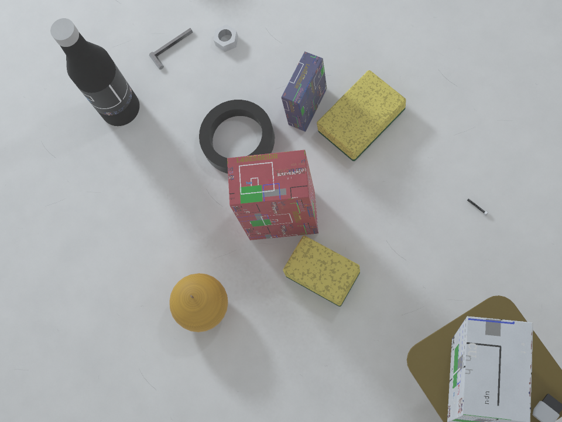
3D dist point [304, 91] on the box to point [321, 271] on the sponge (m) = 0.238
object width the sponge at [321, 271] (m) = 0.059
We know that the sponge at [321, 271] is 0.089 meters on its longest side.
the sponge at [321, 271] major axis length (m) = 0.089
